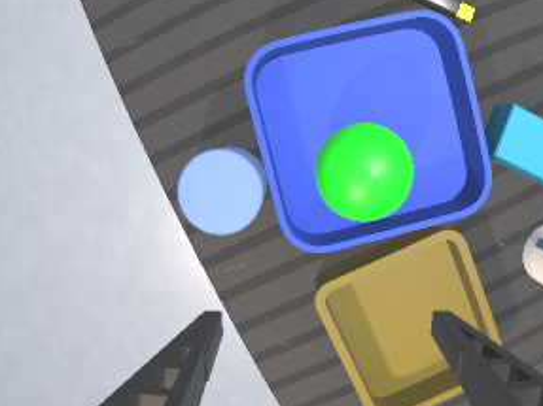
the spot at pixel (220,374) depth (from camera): 135.8 cm
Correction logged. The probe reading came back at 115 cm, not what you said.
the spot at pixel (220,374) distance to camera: 115 cm
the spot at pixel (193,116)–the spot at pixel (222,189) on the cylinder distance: 6.4 cm
